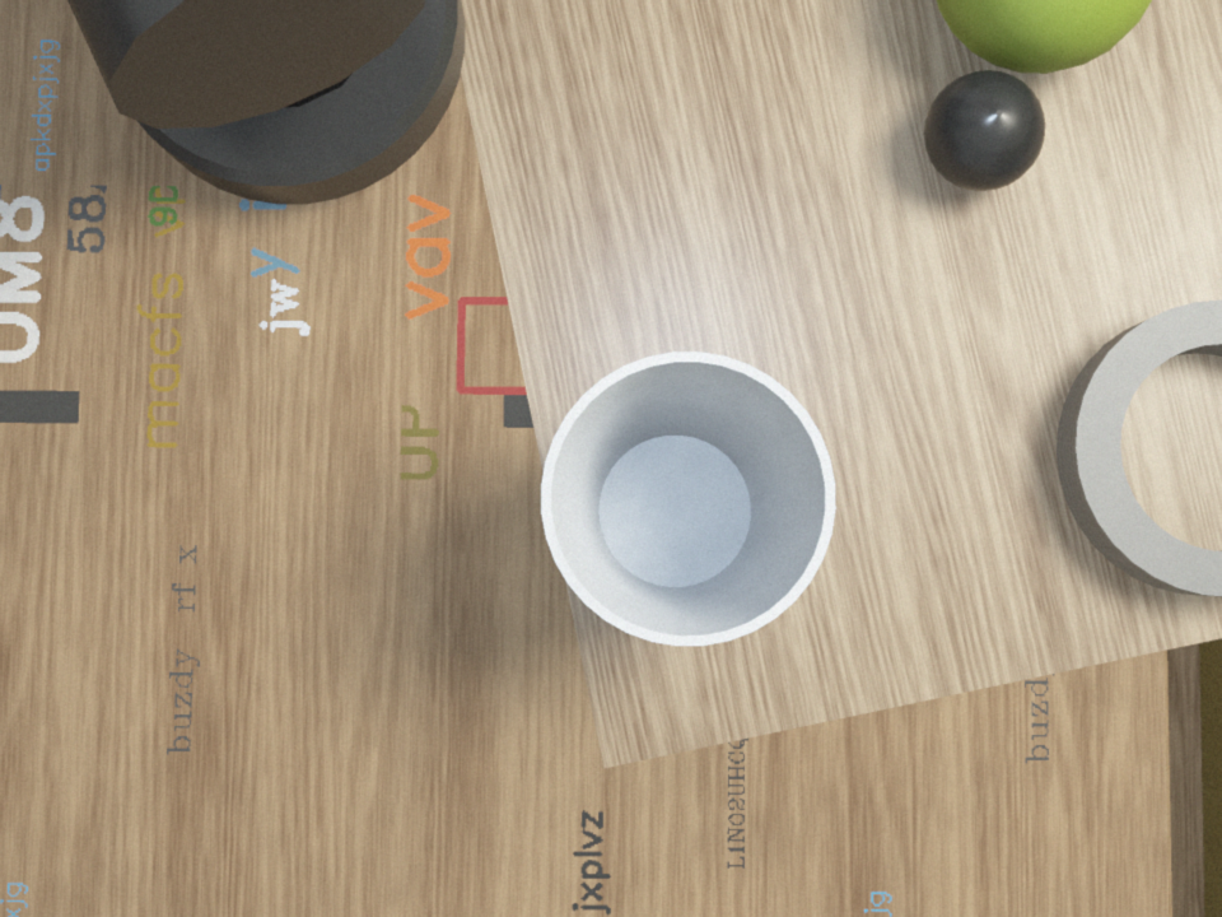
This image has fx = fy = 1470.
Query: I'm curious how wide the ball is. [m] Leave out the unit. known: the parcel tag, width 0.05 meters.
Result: 0.042
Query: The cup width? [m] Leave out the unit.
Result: 0.09
